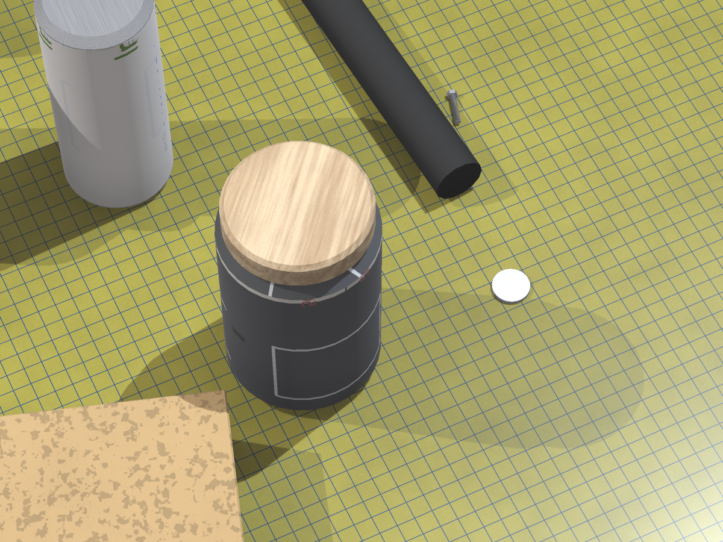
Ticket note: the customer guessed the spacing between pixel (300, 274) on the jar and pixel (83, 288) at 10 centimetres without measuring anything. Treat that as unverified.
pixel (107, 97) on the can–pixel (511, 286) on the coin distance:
21 centimetres
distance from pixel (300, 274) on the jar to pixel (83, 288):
17.2 centimetres
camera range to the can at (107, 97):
108.4 centimetres
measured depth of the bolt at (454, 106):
119.2 centimetres
